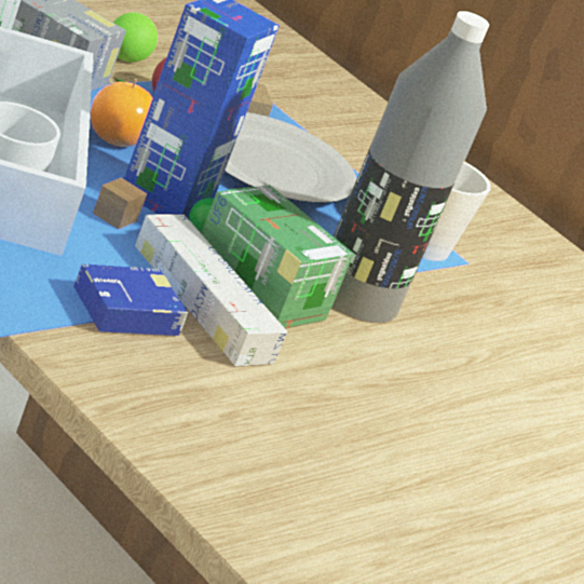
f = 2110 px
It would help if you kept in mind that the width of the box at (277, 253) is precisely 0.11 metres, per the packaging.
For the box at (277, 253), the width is 0.11 metres.
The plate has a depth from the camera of 2.86 metres.
